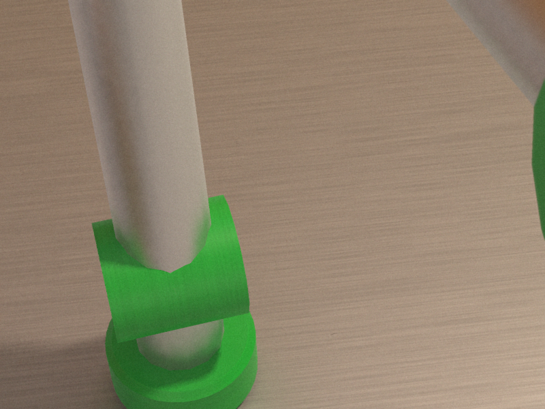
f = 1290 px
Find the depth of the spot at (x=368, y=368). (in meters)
0.715 m
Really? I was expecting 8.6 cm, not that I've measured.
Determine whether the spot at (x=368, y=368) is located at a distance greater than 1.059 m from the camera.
no
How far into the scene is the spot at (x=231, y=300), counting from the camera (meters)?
0.63 m
